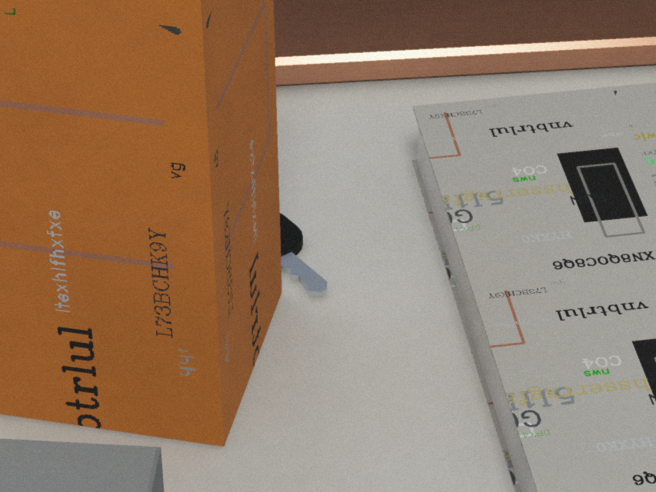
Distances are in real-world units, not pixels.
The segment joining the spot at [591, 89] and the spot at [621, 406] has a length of 155 millimetres.
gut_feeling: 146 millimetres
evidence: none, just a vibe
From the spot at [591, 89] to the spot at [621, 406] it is 155 millimetres.
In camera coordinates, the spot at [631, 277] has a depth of 677 millimetres.
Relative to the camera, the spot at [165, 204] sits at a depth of 603 millimetres.
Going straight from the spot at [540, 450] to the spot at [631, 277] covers 81 millimetres.
